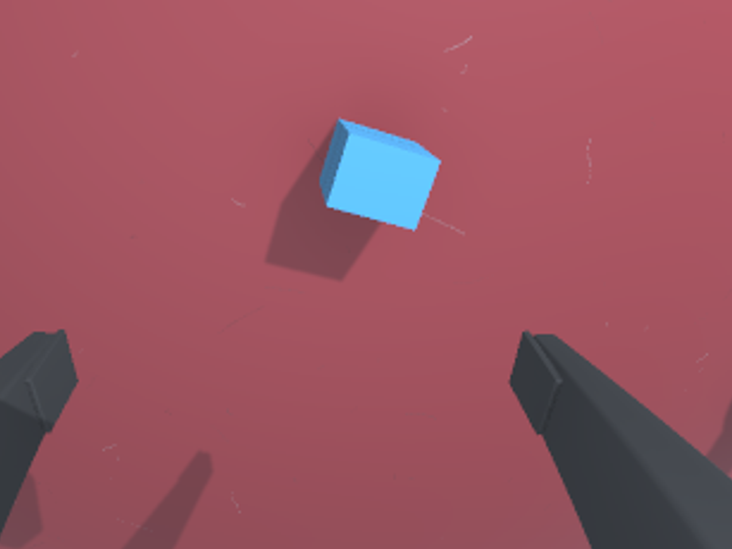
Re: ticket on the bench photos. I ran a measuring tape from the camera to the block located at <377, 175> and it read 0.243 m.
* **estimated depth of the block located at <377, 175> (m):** 0.243
